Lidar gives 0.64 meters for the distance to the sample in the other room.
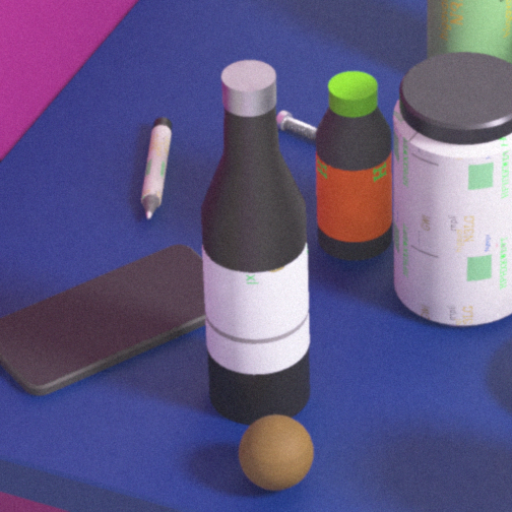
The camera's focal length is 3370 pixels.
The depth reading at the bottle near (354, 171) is 2.06 meters.
